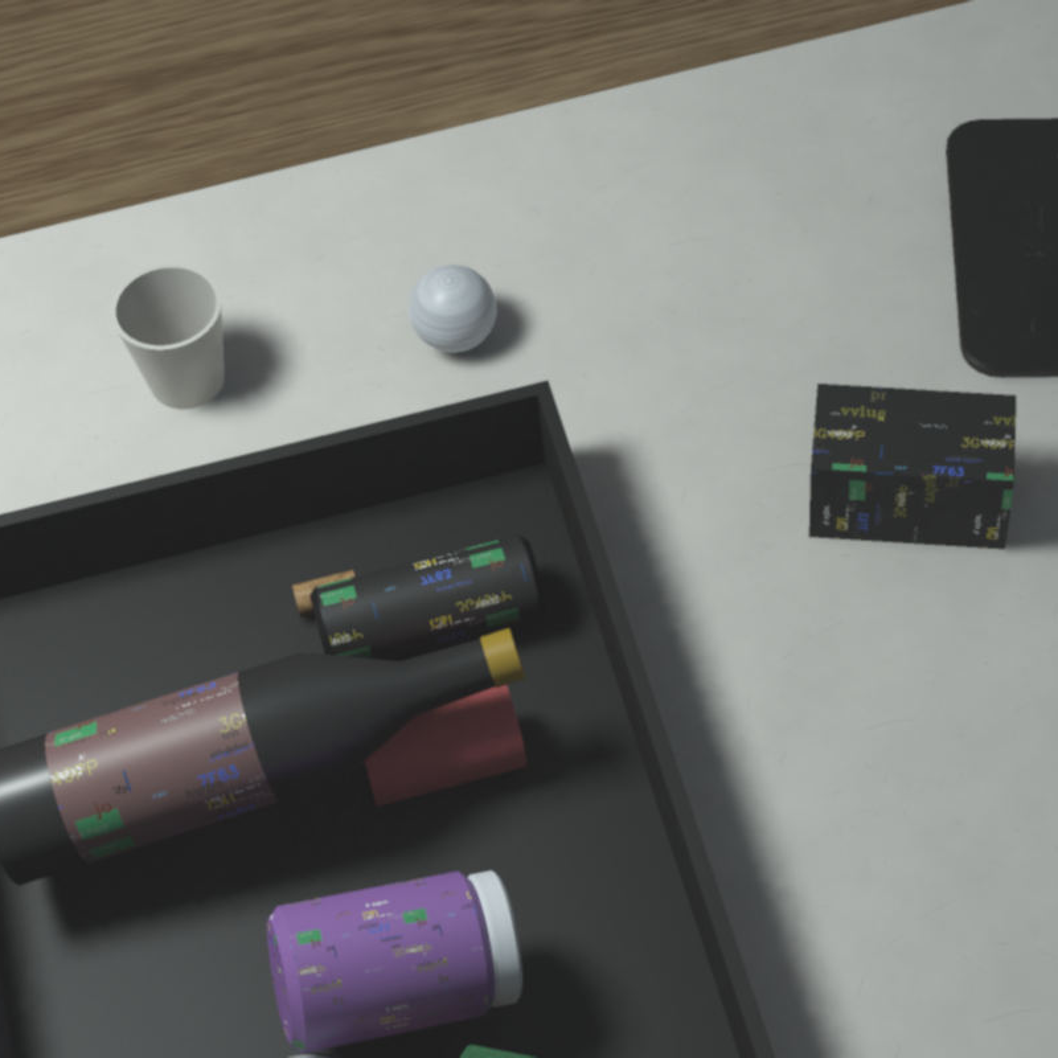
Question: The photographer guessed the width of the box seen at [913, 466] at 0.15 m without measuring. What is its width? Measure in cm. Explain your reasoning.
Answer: Distance from the camera ≈ 163.9 cm
Opposite edges: (811, 459), (1013, 472)
Size in the image = √((1013 − 811)² + (472 − 459)²) = 202 px
Focal length ≈ 2730 px
Actual size = distance from the camera × size in the image / focal length = 163.9 × 202 / 2730 = 12.1 cm
